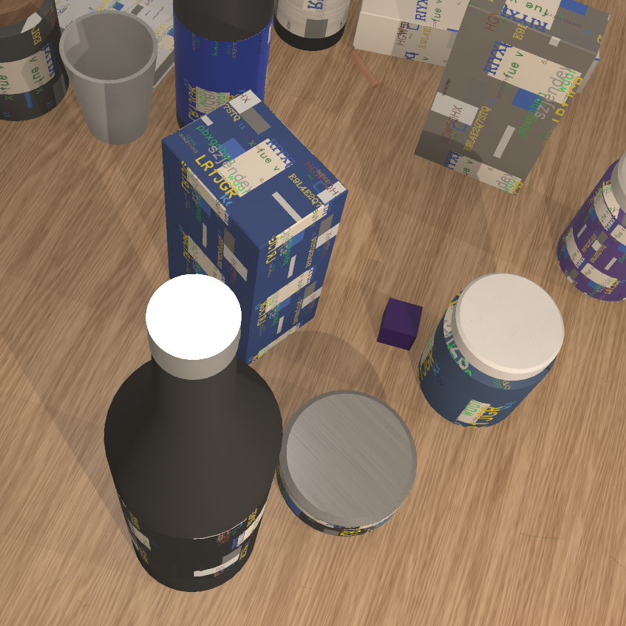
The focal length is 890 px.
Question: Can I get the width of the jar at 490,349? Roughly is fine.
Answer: ~7 centimetres

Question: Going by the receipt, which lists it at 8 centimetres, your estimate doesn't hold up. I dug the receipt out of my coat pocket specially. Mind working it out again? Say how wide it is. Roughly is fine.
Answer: 8 centimetres

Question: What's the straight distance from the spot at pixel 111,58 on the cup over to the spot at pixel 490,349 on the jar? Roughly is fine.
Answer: ~41 centimetres

